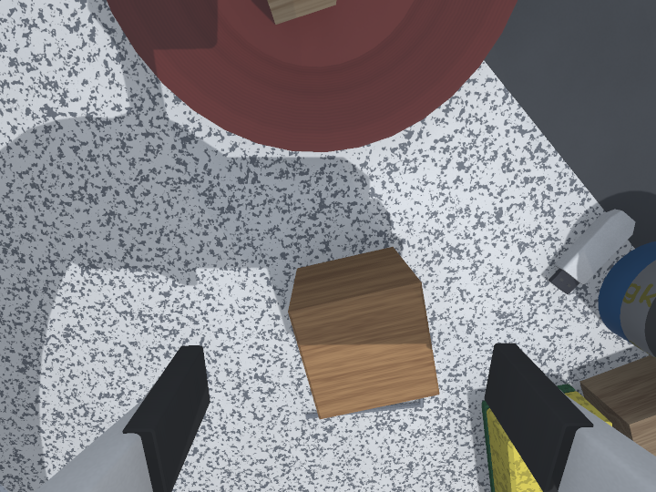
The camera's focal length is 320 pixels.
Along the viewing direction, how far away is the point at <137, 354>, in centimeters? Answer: It's 19.7 centimetres away.
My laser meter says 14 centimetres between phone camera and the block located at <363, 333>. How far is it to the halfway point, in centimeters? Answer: That would be 7 centimetres.
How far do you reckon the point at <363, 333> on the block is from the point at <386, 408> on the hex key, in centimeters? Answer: I get 10.8 centimetres.
